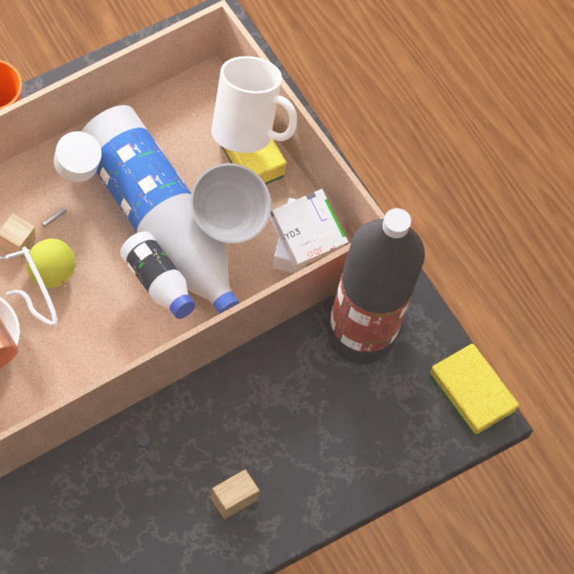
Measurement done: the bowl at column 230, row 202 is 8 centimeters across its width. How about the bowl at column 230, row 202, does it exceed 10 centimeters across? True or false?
False.

